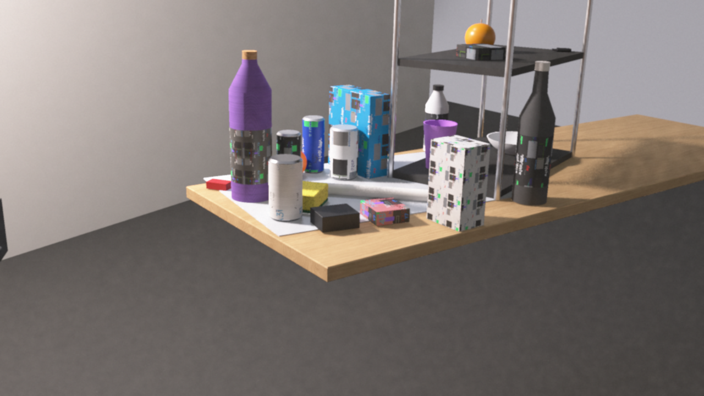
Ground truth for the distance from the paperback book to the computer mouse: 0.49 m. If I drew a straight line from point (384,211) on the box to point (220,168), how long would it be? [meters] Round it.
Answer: Going straight from point (384,211) on the box to point (220,168) covers 3.3 m.
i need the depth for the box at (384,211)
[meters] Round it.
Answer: The box at (384,211) is at a depth of 1.4 m.
